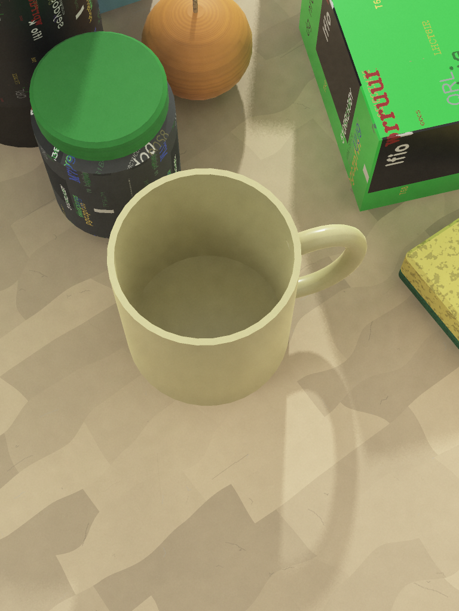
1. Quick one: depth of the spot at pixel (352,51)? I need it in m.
Roughly 0.483 m
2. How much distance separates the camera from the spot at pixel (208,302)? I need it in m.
Roughly 0.511 m
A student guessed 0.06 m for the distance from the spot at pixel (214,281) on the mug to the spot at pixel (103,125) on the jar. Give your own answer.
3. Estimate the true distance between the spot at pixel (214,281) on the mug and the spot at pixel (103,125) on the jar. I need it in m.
Roughly 0.109 m
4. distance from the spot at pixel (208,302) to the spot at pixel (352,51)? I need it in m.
Roughly 0.142 m
